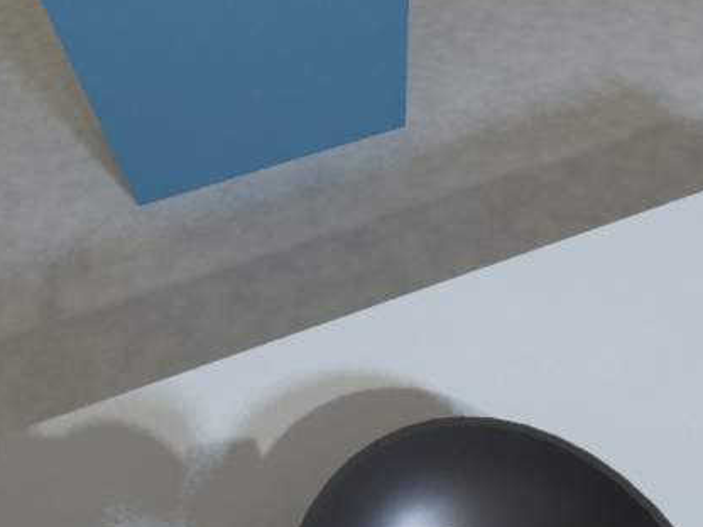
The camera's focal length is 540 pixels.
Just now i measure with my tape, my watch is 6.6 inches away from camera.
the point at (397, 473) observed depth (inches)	6.8
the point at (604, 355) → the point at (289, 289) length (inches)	35.2
